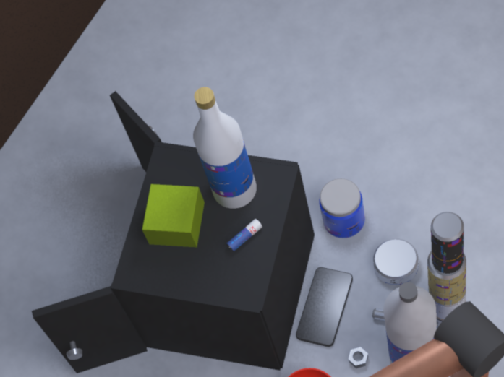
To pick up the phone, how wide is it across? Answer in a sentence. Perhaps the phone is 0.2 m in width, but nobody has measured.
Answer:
I'd estimate 0.07 m.
